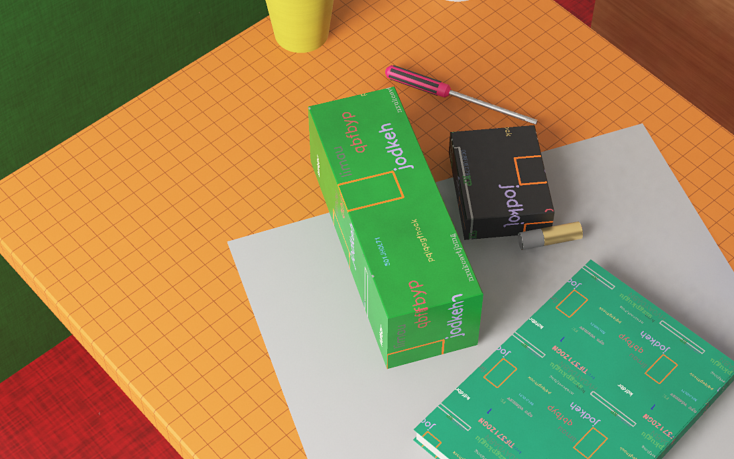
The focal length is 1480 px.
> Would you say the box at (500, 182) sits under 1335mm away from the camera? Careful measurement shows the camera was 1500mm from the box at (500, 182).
nope
